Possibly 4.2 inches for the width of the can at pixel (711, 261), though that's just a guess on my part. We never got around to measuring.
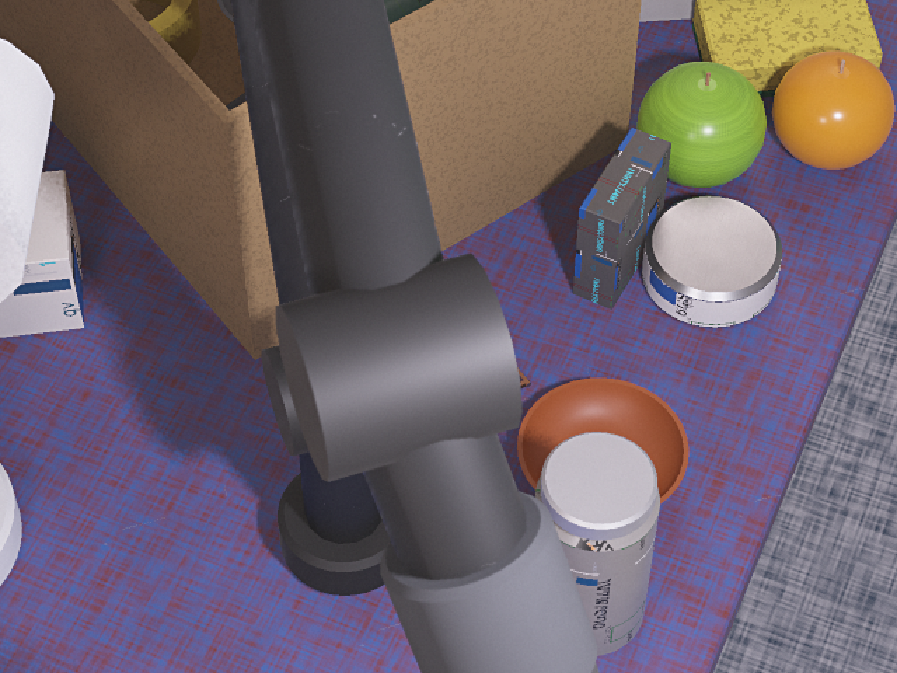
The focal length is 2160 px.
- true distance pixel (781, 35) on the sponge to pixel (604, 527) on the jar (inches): 19.2
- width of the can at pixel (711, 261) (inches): 3.3
